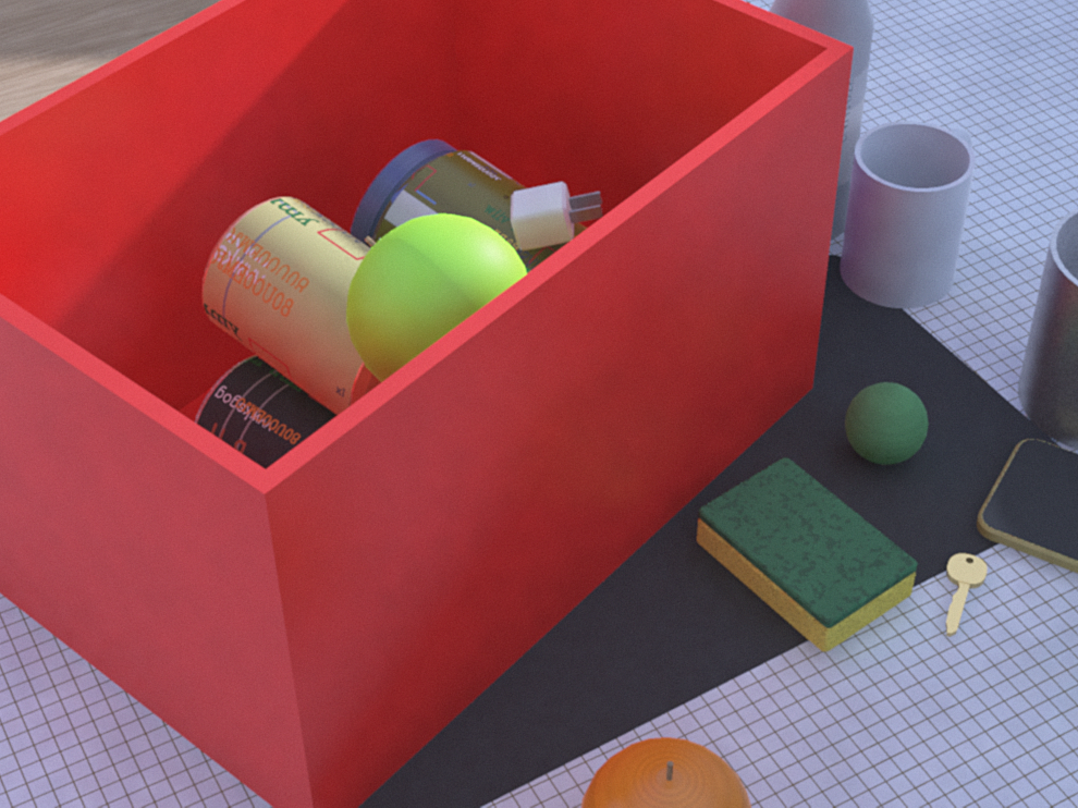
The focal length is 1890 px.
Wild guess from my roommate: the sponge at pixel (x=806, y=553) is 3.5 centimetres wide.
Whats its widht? The width of the sponge at pixel (x=806, y=553) is 6.5 centimetres.
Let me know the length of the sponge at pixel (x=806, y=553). The true length of the sponge at pixel (x=806, y=553), not its pixel size, is 9.7 centimetres.
